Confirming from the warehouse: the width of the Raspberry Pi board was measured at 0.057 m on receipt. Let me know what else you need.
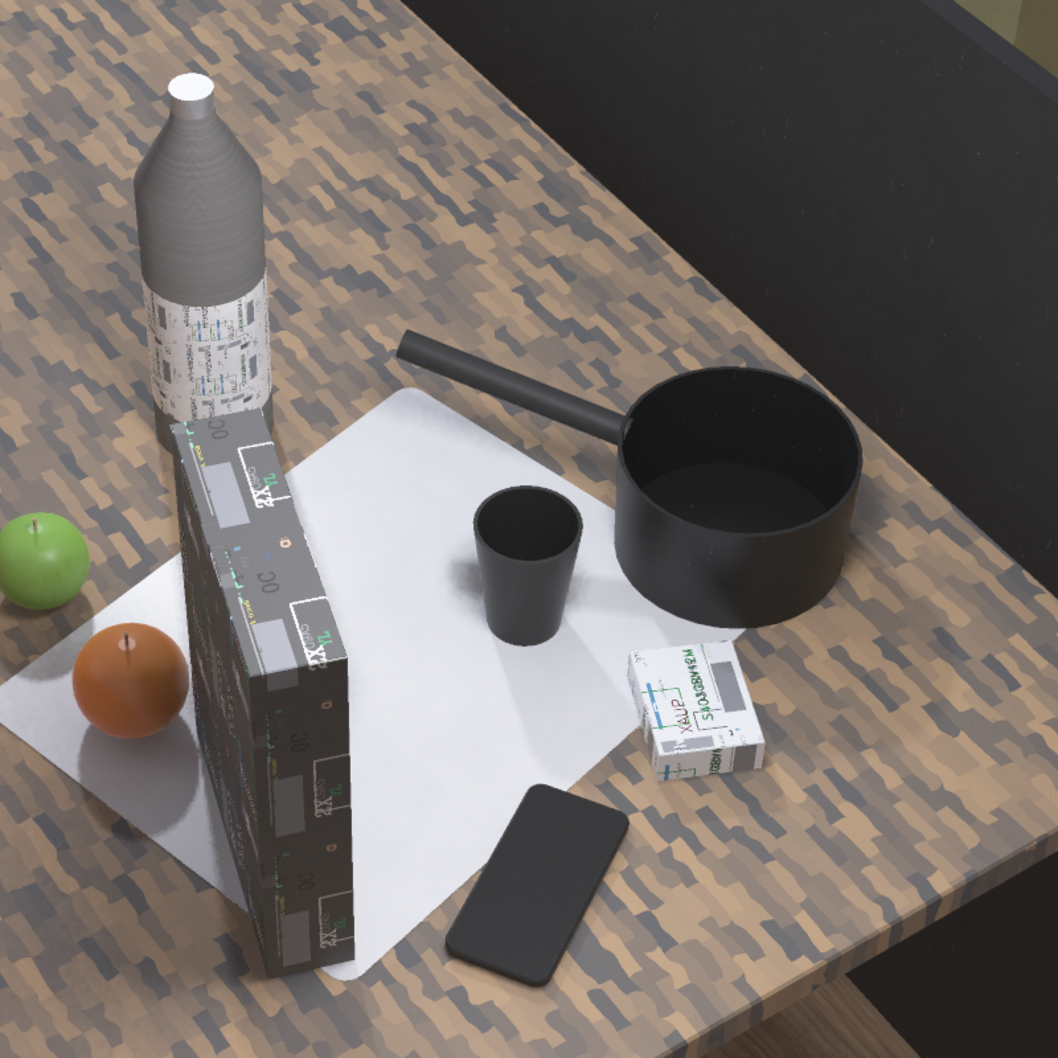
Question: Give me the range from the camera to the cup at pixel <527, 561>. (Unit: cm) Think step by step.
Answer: Real span ≈ 6.3 cm
Edge pixels: (479, 566), (573, 566)
Span in the image = 573 - 479 = 94 px
Focal length ≈ 2760 px
Depth = focal length * real span / span in the image = 2760 * 6.3 / 94 = 185.0 cm
